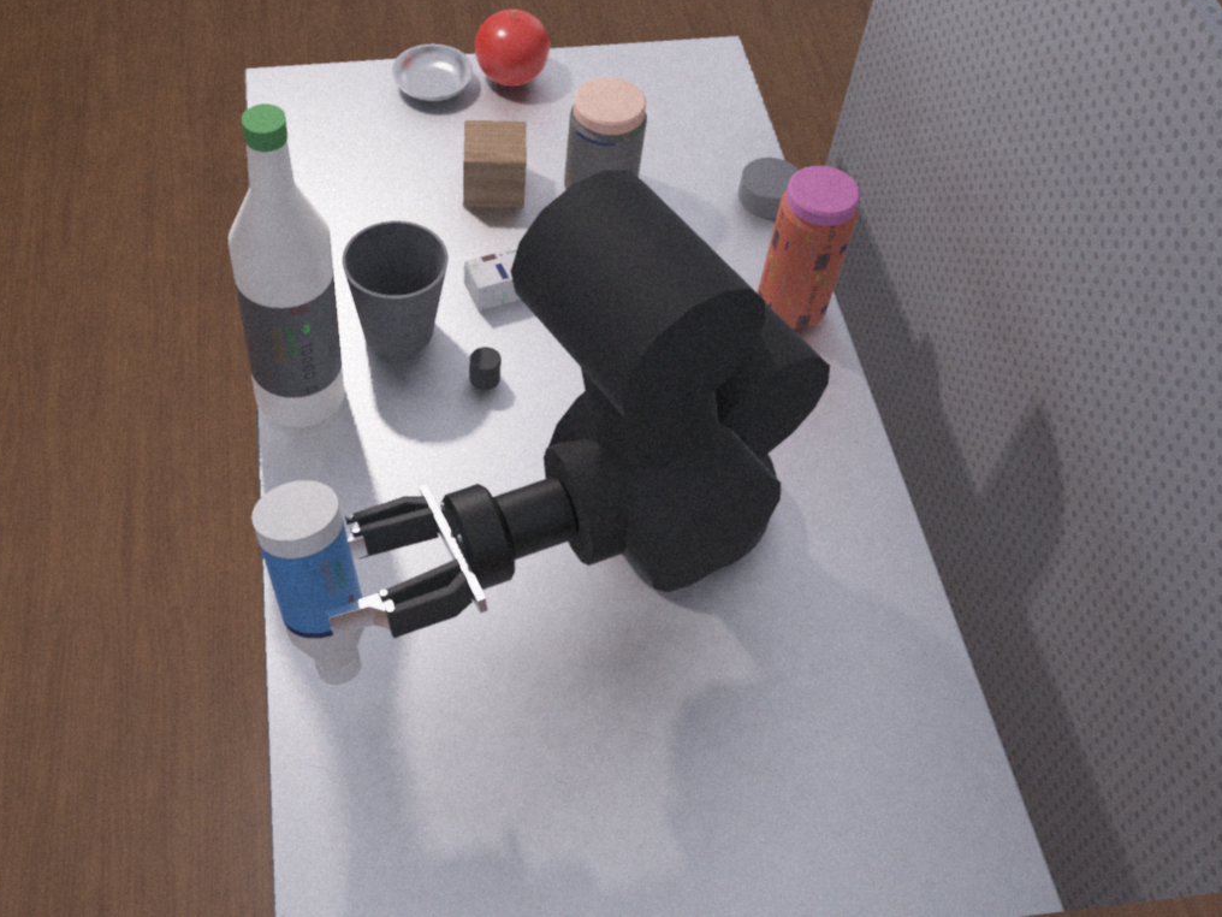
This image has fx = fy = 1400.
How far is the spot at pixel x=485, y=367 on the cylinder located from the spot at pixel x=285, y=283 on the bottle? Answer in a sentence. It comes to 8.5 inches.
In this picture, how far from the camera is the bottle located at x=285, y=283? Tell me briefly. Looks like 40.4 inches.
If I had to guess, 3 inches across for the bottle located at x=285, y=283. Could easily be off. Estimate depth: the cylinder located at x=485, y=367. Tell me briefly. 46.1 inches.
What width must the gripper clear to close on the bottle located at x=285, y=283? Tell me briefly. 2.8 inches, roughly.
